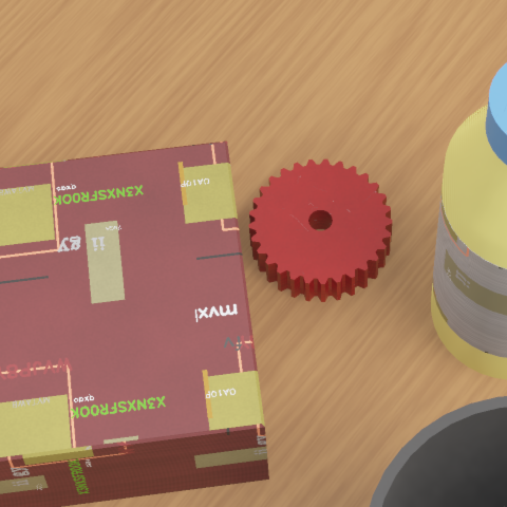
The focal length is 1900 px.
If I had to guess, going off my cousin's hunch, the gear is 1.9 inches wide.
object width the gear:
1.7 inches.
